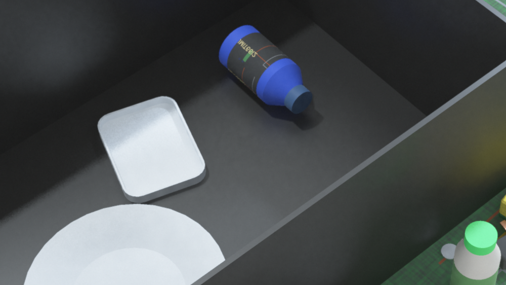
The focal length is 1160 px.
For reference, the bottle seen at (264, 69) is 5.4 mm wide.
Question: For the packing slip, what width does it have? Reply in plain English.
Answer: That 5.4 mm doesn't fit this picture. I'd estimate 5.4 centimeters.

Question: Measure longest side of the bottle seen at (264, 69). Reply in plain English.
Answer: I make the bottle seen at (264, 69) about 12.1 centimeters.

